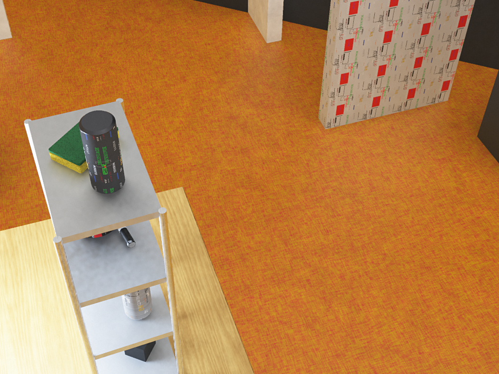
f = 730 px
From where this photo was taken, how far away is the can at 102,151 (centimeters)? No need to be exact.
around 107 cm

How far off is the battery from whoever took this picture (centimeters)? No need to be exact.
around 128 cm

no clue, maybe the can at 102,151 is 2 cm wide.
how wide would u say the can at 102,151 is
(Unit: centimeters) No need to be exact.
around 5 cm

